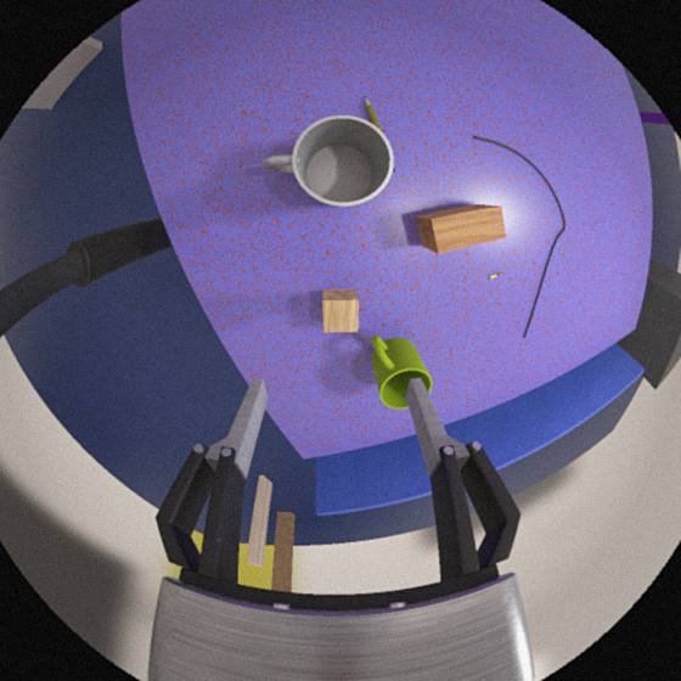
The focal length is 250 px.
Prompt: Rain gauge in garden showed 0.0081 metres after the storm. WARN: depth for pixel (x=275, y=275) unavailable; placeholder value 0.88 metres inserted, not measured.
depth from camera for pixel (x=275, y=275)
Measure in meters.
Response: 0.306 metres

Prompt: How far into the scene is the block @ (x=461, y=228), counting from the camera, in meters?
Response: 0.229 metres

